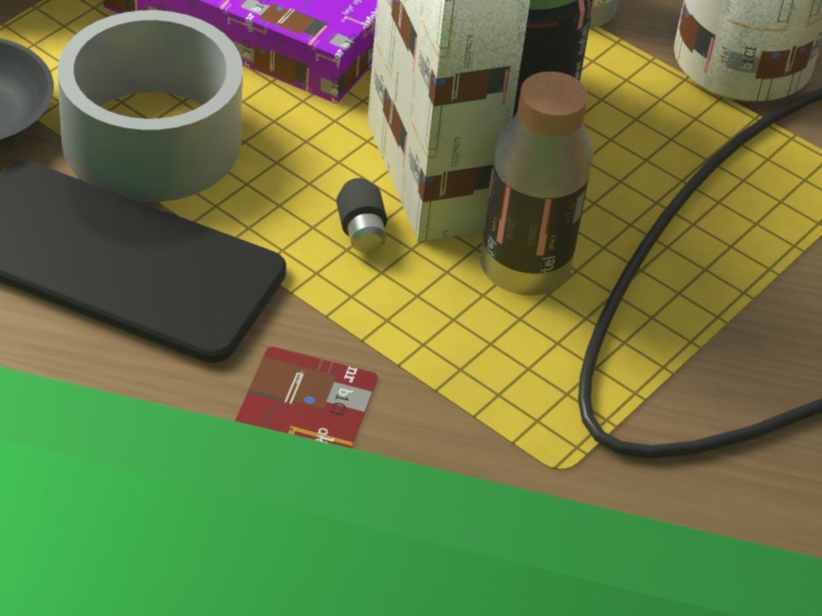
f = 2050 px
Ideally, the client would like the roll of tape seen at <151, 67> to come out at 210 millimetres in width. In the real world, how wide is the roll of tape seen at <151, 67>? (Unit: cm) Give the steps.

Distance ≈ 100.6 cm
Endpoints: (60, 106), (241, 106)
Apparent size = 241 - 60 = 181 px
True size = distance × apparent size / focal length = 100.6 × 181 / 2050 = 8.9 cm
